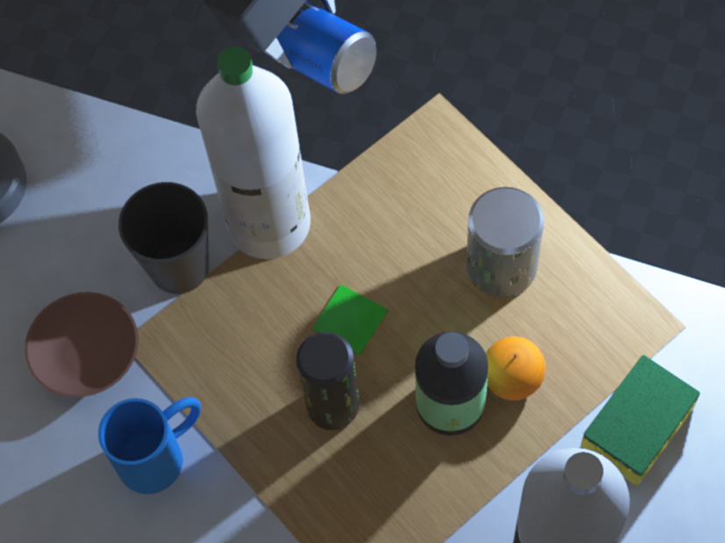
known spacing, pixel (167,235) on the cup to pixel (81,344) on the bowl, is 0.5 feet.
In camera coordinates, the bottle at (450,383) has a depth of 5 feet.
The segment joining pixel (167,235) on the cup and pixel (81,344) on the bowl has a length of 0.5 feet.
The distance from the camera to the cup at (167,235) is 5.6 feet.
